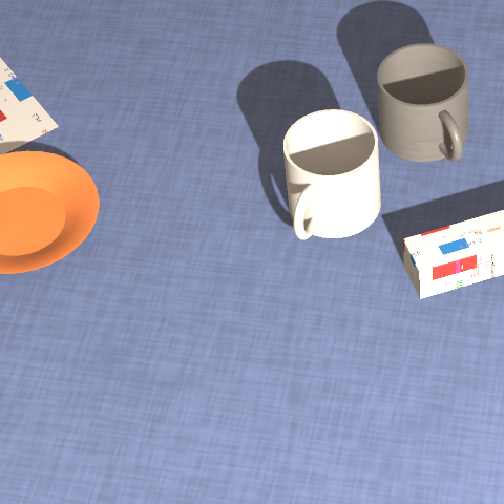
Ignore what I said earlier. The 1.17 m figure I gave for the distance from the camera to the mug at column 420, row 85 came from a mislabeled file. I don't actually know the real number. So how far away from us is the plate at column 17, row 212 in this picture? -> Around 1.98 m.
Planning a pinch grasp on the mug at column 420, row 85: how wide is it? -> Around 0.09 m.
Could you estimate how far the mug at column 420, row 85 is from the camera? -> Around 2 m.
